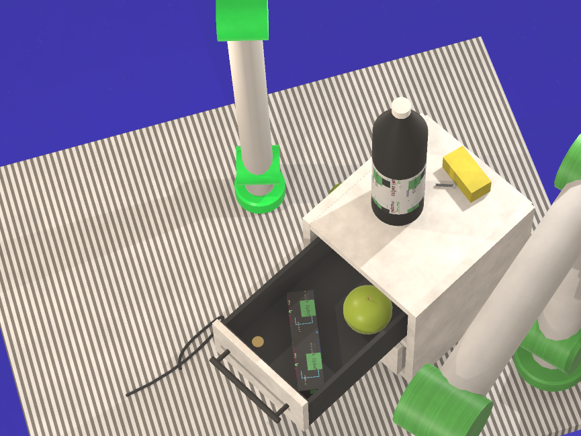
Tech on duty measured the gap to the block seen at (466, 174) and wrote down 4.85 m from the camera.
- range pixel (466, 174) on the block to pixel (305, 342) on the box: 0.52 m
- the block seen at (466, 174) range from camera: 4.85 m
